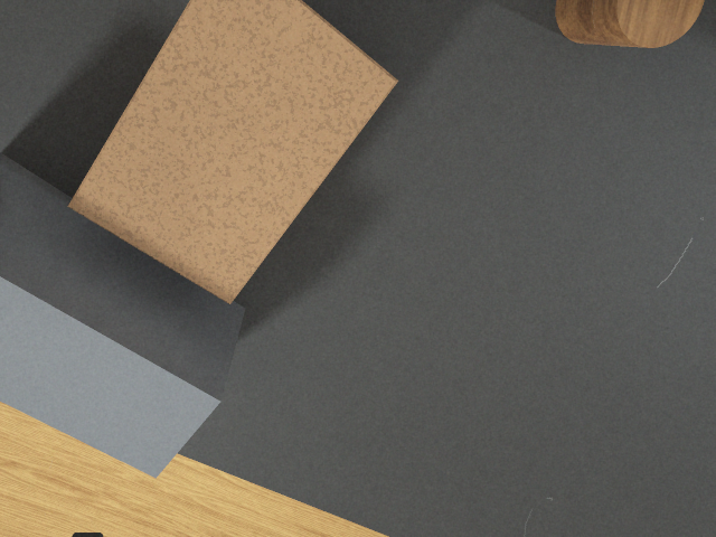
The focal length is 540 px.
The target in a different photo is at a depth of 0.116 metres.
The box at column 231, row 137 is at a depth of 0.179 metres.
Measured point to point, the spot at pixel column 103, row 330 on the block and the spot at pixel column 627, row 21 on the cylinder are 0.197 metres apart.
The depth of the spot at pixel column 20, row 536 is 1.415 metres.
